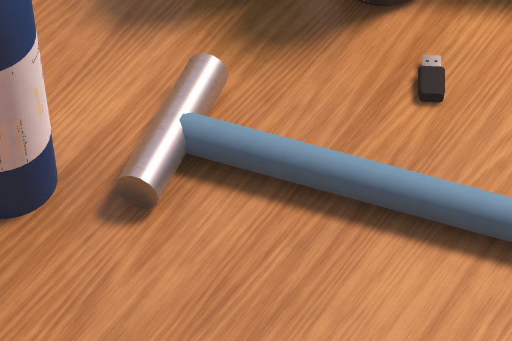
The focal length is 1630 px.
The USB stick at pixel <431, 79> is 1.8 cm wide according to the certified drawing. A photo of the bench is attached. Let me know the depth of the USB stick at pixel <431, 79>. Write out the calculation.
True size: about 1.8 cm, as given
Edge pixels: (418, 78), (444, 78)
Apparent size = 444 - 418 = 26 px
Depth = focal length * true size / apparent size = 1630 * 1.8 / 26 = 112.8 cm
